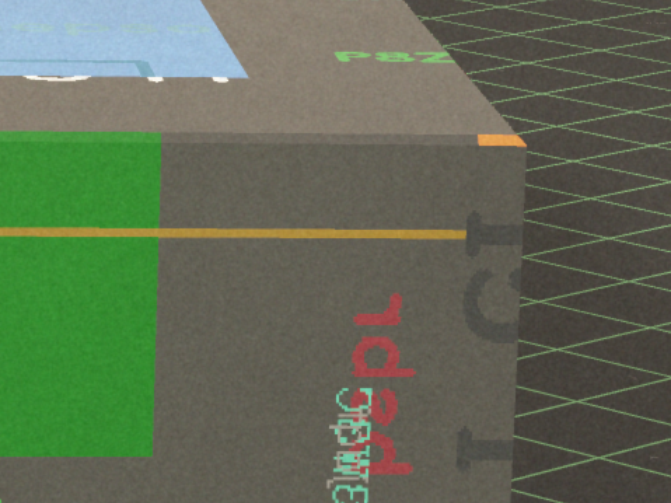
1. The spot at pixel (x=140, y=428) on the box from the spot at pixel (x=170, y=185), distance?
2.3 centimeters.
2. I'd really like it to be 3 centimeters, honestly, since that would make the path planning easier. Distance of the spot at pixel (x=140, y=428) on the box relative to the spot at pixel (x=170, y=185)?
2.3 centimeters.
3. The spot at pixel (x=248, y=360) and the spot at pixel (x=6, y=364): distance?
2.2 centimeters.
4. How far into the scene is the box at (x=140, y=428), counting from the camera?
47 centimeters.
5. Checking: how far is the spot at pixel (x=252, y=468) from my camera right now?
47.3 centimeters.
